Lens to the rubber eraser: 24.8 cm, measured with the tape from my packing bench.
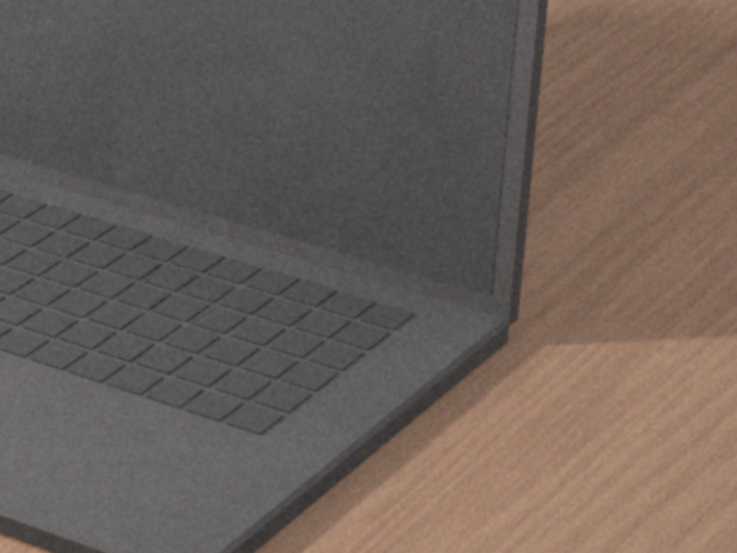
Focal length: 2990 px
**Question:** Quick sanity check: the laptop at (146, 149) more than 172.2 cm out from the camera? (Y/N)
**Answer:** N

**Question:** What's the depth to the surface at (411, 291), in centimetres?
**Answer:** 124.1

